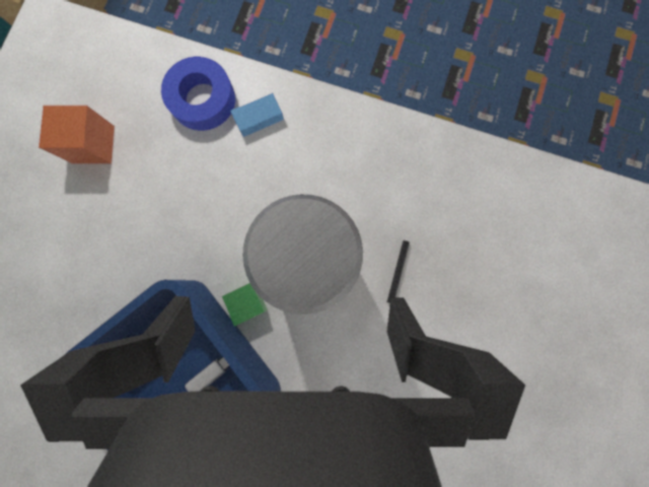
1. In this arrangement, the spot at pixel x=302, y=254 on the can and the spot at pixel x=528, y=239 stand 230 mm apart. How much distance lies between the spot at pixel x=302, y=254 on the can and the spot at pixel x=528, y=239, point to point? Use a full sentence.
The Euclidean distance from the spot at pixel x=302, y=254 on the can to the spot at pixel x=528, y=239 measures 230 mm.
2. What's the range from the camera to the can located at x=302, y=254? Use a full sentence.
Seen from the camera, the can located at x=302, y=254 lies at a depth of 197 mm.
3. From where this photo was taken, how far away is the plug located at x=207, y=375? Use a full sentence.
The plug located at x=207, y=375 is at a depth of 281 mm.
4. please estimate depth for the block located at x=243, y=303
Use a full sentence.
The camera is separated from the block located at x=243, y=303 by 284 mm.
